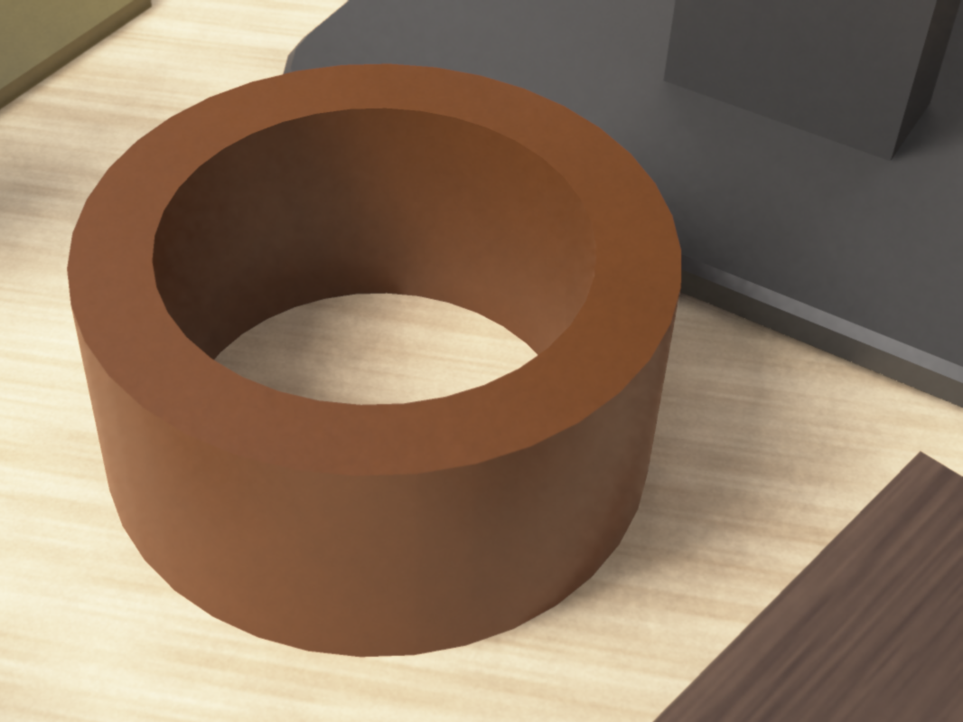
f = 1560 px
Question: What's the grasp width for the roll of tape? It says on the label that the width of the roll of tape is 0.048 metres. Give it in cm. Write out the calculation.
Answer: Physical span: about 4.8 cm, as given
No estimate is needed, so the answer is 4.8 cm.
